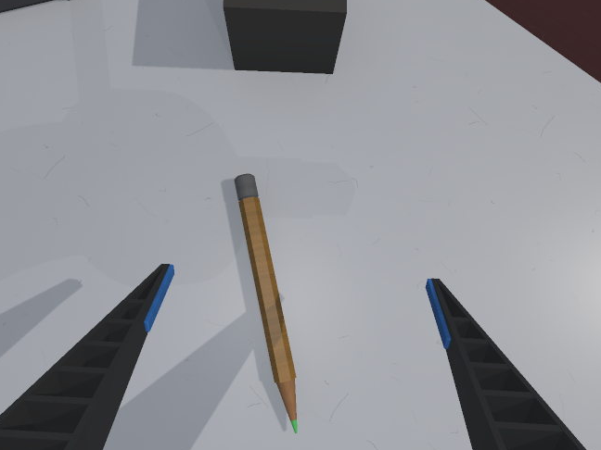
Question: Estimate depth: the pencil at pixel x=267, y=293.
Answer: 20.9 cm.

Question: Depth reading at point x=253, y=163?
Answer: 22.9 cm.

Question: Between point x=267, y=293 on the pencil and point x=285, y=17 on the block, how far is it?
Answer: 12 cm.

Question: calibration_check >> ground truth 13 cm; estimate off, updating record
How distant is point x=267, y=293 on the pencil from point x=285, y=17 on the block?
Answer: 13 cm.

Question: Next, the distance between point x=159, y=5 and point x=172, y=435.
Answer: 23.2 cm.

